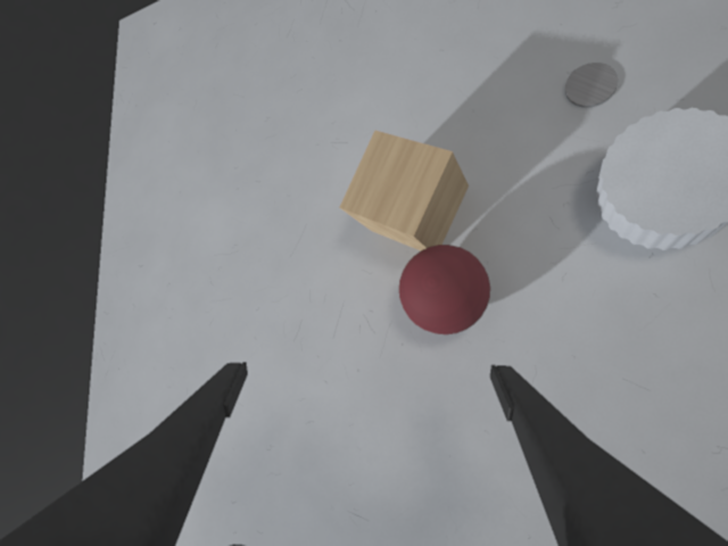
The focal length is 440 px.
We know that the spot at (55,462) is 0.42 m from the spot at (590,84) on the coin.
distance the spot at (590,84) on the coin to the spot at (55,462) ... 0.42 m.
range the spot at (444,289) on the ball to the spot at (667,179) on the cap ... 0.099 m.
